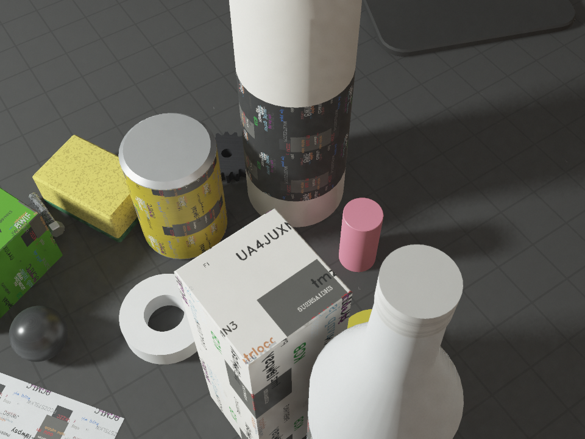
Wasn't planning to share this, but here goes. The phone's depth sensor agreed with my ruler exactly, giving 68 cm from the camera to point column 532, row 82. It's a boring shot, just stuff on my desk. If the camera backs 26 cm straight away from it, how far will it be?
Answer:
94 cm
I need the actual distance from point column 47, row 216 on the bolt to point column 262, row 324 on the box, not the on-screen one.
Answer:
32 cm
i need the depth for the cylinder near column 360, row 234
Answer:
52 cm
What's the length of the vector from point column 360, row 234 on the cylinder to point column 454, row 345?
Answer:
11 cm
